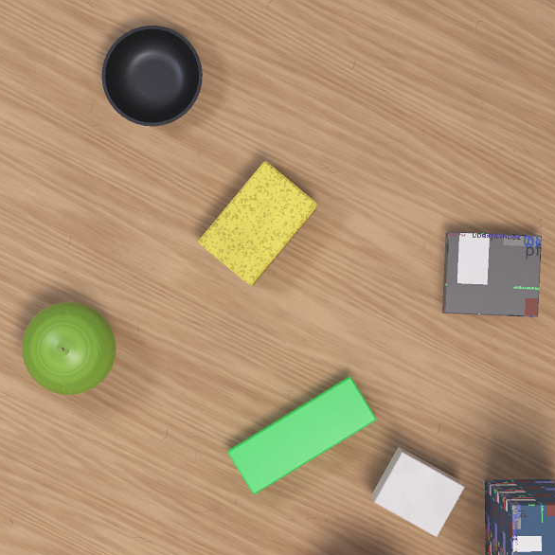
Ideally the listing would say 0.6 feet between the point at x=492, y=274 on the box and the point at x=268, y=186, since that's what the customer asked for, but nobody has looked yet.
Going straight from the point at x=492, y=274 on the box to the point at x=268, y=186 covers 0.7 feet.
